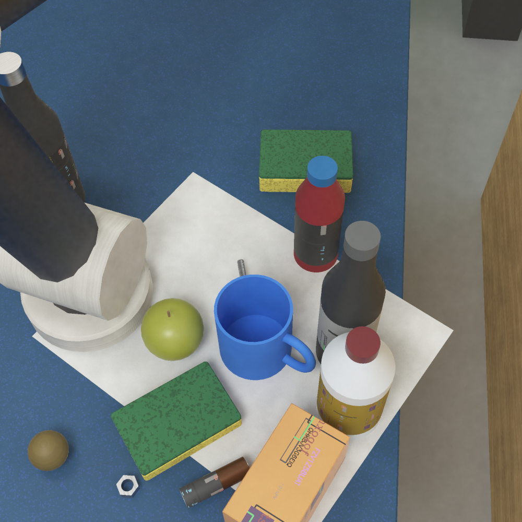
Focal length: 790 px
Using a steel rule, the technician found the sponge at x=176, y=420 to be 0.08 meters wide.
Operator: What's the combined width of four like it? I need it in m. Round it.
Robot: 0.32 meters
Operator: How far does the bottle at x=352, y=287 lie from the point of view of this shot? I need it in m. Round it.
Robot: 0.74 meters
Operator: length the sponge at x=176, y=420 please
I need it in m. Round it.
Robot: 0.12 meters
